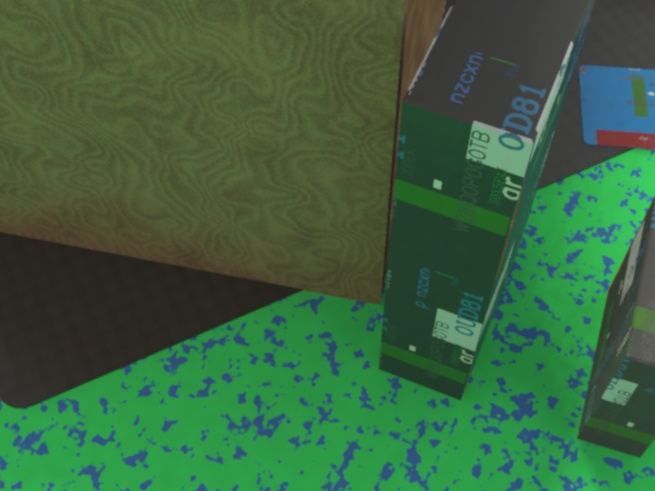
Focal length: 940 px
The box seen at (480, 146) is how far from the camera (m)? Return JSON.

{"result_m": 0.26}

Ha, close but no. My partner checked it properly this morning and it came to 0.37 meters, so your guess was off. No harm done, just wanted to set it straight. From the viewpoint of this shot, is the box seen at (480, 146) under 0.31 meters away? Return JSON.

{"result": false}

